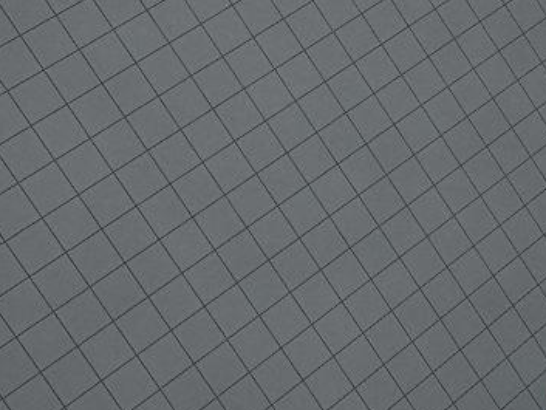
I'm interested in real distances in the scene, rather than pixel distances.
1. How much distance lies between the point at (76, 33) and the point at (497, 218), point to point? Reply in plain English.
The straight-line distance between the point at (76, 33) and the point at (497, 218) is 235mm.
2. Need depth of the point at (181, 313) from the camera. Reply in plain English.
The point at (181, 313) sits 356mm from the camera.
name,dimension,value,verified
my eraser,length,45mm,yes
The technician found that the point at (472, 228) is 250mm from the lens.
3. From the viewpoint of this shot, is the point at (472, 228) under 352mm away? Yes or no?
yes
